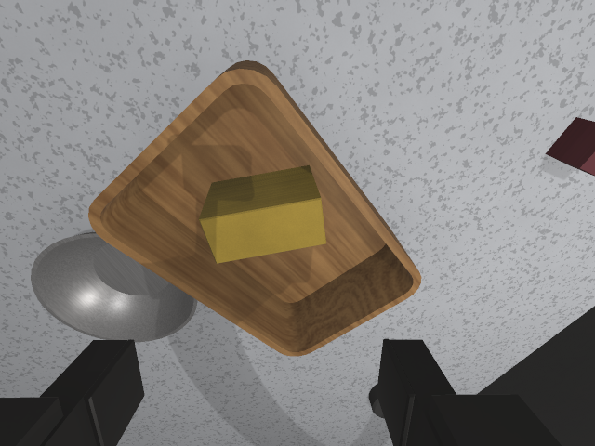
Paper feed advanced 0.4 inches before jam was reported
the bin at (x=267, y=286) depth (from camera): 11.3 inches
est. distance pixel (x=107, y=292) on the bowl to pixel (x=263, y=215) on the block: 7.5 inches
